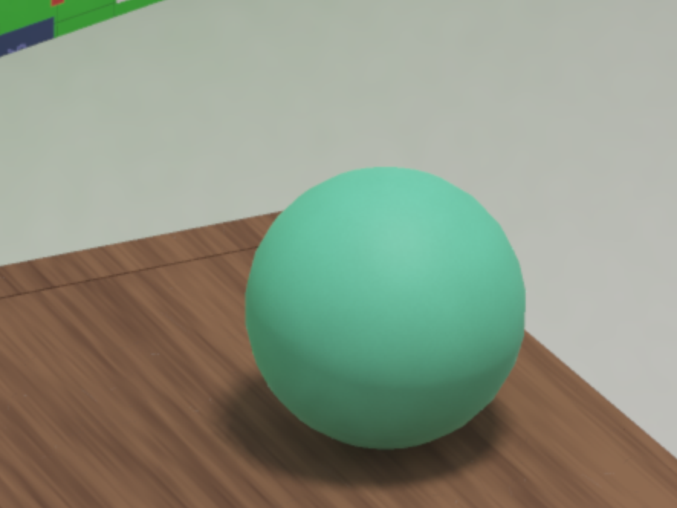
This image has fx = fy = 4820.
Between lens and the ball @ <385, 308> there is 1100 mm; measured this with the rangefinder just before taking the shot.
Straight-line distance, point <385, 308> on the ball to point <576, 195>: 568 mm.
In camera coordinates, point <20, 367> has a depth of 1175 mm.
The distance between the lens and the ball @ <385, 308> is 1100 mm.
